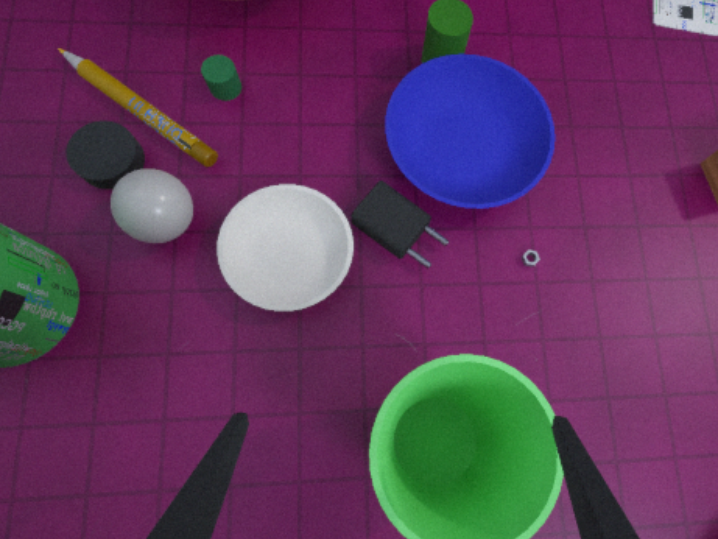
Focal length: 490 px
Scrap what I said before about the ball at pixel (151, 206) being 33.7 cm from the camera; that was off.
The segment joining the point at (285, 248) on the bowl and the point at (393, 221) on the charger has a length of 6.9 cm.
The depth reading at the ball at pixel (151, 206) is 28.7 cm.
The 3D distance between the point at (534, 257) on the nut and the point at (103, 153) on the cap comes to 27.8 cm.
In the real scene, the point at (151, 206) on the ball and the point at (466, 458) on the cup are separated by 22.7 cm, point to point.
